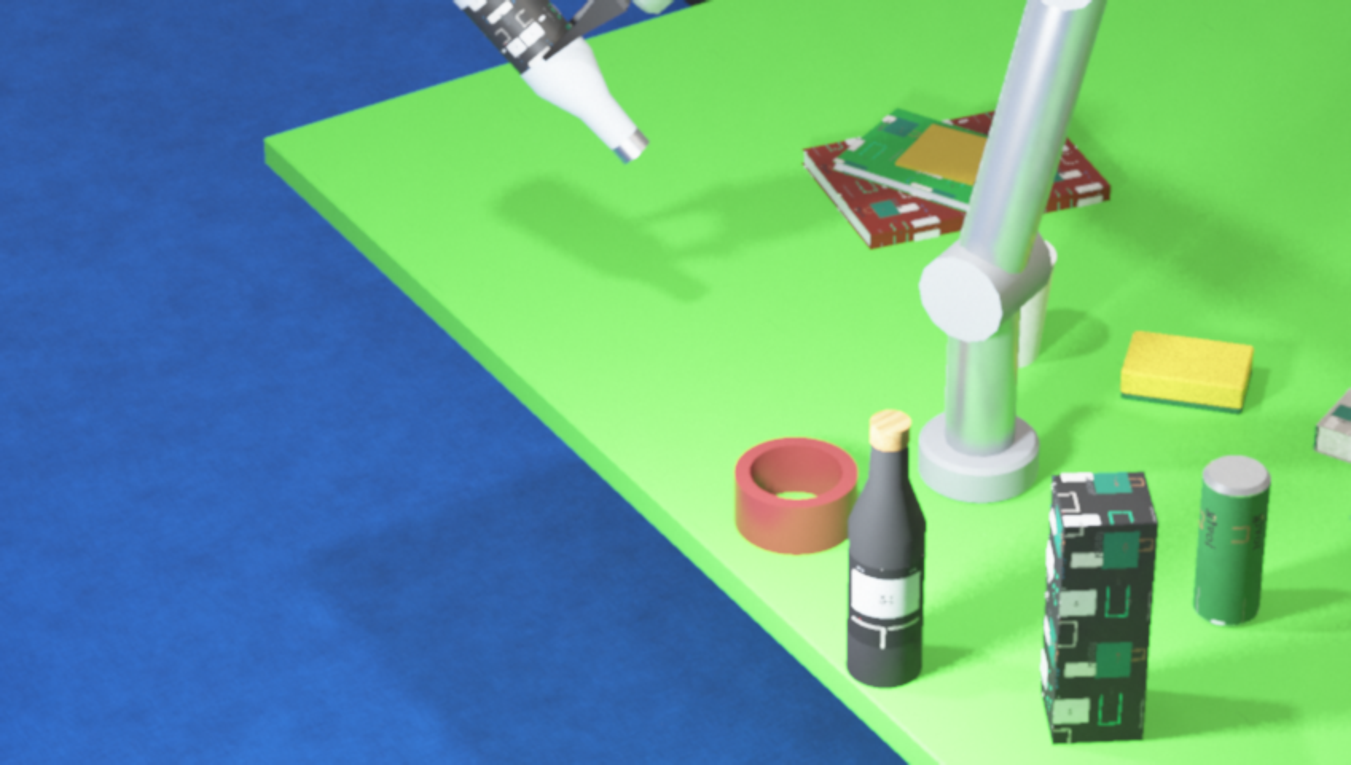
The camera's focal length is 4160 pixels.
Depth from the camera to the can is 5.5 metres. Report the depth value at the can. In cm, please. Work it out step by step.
Depth = 550.0 cm, as given
So the depth is 550.0 cm.
